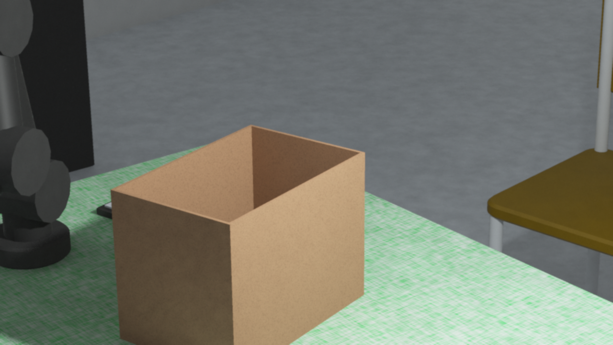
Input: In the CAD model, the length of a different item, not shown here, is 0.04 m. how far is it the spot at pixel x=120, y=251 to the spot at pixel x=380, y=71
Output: Roughly 3.32 m
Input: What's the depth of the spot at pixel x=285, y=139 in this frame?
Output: Roughly 2.11 m
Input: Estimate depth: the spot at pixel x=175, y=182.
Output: Roughly 2.03 m
